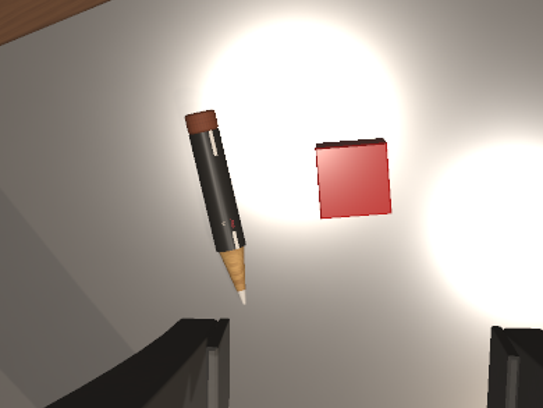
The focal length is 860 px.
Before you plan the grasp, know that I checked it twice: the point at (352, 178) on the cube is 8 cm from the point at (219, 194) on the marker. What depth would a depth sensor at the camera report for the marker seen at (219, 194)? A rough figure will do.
50 cm
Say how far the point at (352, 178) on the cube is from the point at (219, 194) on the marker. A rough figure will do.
8 cm
